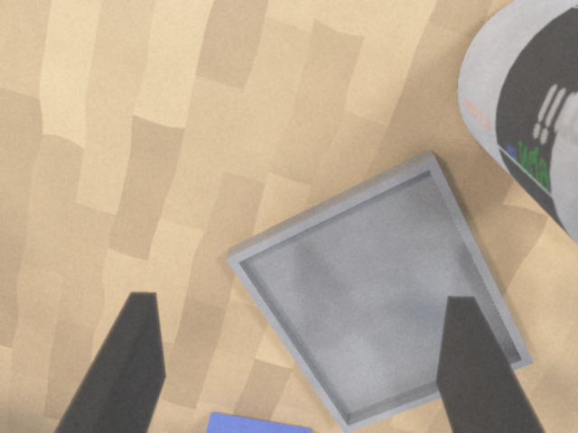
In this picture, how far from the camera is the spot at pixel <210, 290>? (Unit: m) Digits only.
0.26
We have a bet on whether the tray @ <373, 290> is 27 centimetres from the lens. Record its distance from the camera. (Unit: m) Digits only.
0.251
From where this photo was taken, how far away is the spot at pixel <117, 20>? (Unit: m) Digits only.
0.212
